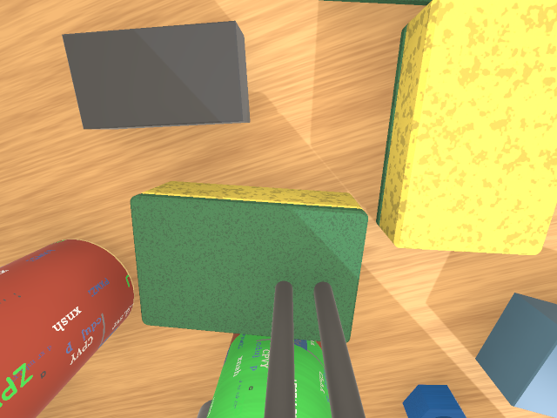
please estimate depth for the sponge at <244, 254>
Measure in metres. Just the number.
0.125
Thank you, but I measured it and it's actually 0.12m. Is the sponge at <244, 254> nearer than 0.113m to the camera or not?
Nope
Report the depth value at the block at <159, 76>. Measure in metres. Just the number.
0.118
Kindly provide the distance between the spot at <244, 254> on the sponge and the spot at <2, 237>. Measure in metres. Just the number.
0.162
